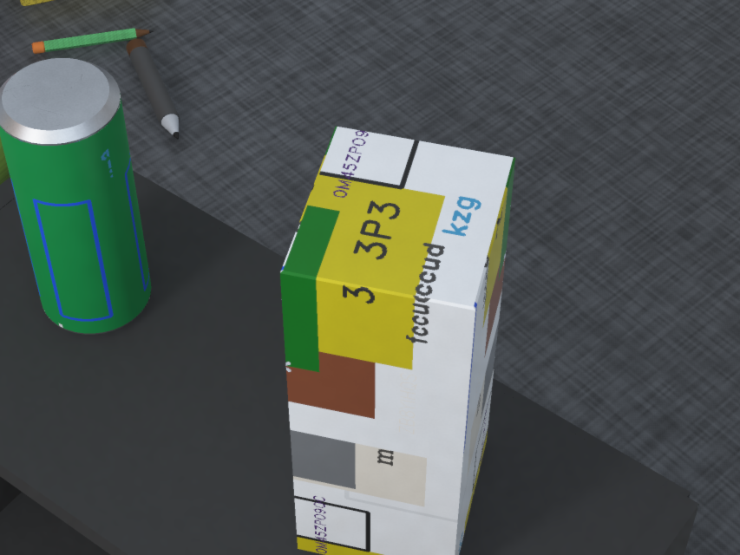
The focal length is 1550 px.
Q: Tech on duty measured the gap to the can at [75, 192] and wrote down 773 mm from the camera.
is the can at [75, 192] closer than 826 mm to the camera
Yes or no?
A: yes
